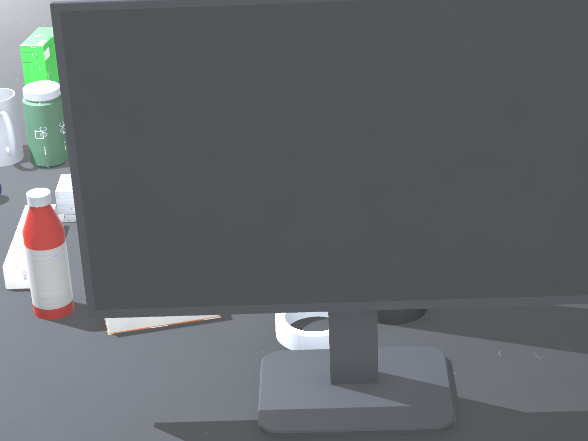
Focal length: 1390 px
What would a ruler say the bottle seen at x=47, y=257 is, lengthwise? Along its longest axis, the bottle seen at x=47, y=257 measures 0.17m.
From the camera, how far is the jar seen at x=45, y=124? Relative to the camera, the jar seen at x=45, y=124 sits at a depth of 2.17m.
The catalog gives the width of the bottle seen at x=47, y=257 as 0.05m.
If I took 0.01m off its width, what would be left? That comes to 0.04m.
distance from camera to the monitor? Measured from the camera, the monitor is 1.45m away.
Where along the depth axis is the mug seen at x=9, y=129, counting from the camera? The z-distance from the camera to the mug seen at x=9, y=129 is 2.12m.
